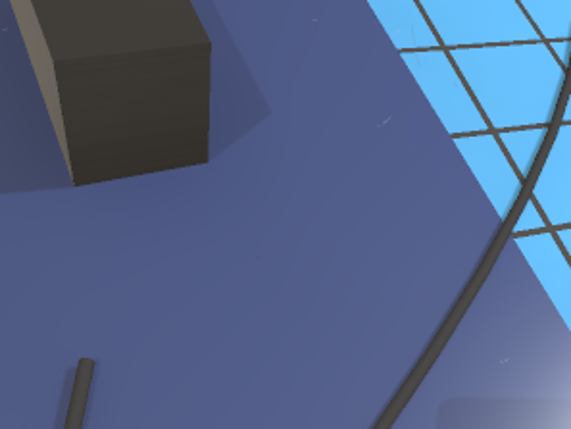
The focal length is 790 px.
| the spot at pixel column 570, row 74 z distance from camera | 34cm |
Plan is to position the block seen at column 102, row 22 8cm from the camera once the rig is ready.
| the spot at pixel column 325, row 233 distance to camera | 27cm |
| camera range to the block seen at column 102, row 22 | 25cm |
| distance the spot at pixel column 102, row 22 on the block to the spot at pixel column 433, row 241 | 12cm |
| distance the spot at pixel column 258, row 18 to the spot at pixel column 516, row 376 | 19cm |
